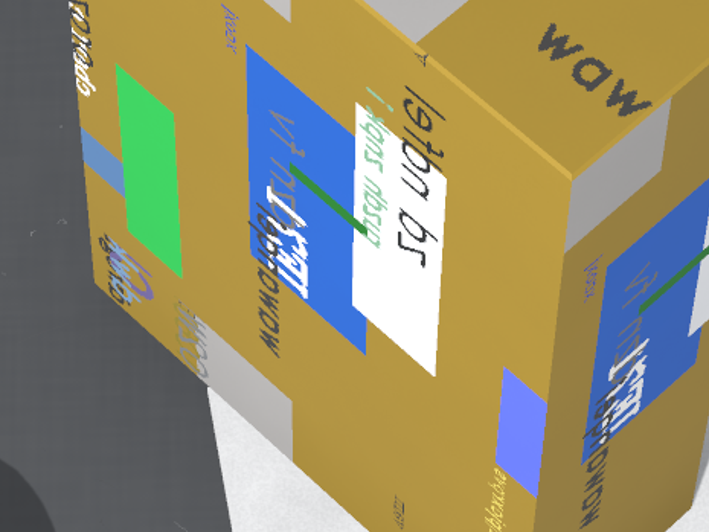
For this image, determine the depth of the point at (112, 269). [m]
0.929
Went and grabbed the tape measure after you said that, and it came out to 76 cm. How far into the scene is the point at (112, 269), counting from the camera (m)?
0.76
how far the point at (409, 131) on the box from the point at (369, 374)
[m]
0.089
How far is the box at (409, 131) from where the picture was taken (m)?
0.615
